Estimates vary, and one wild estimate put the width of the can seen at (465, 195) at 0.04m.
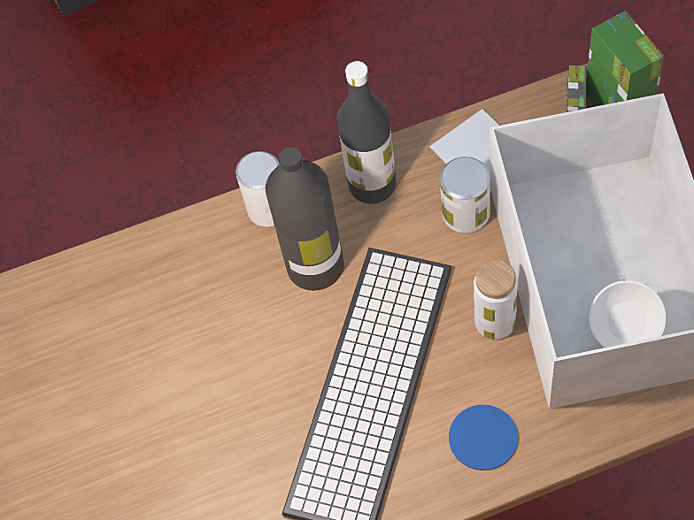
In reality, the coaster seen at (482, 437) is 0.1m wide.
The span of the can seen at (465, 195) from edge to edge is 0.07m.
